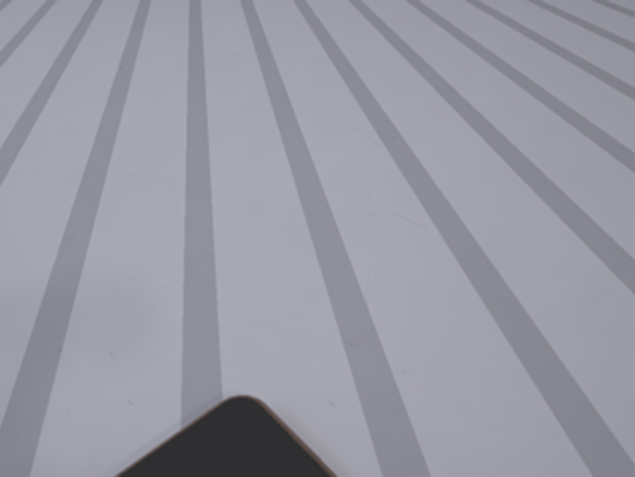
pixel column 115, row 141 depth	32.1 cm
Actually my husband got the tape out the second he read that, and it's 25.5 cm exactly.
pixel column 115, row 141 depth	25.5 cm
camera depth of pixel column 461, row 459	12.5 cm
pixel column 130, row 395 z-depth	13.7 cm
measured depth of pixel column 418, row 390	14 cm
